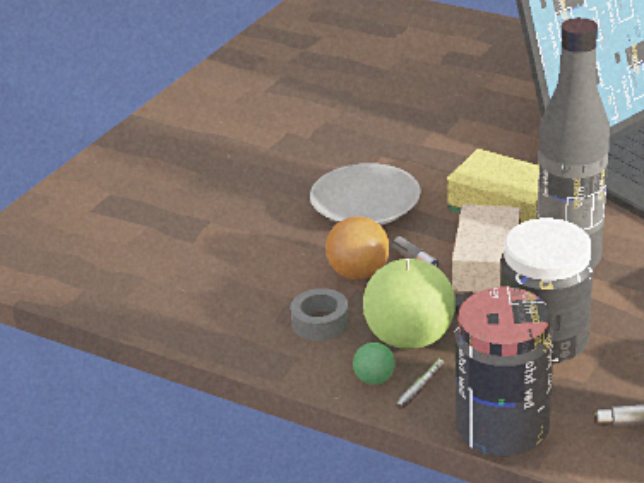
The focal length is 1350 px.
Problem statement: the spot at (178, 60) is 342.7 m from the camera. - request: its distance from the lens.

It looks closer to 342.7 cm, so I'd double-check that 342.7 m.

